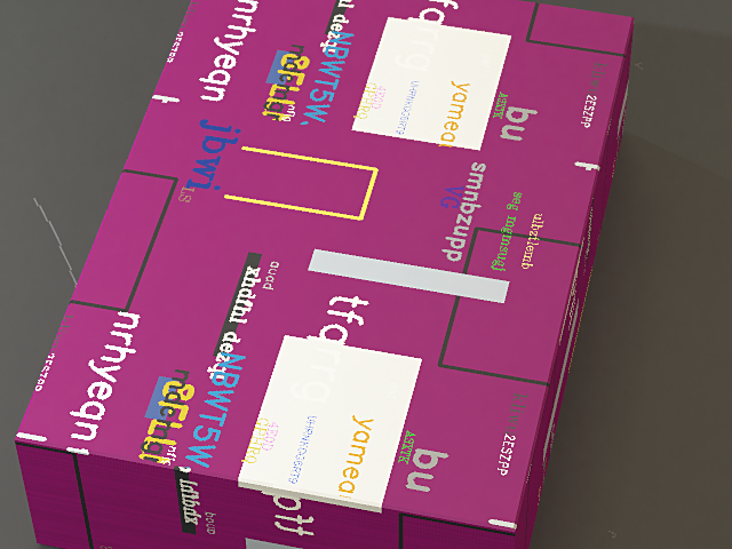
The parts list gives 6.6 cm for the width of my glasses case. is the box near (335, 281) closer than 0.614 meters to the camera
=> No.
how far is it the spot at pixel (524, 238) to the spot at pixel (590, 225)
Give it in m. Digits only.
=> 0.035
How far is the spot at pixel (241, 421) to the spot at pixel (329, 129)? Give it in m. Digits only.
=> 0.126
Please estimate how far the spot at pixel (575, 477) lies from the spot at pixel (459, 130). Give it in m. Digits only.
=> 0.124
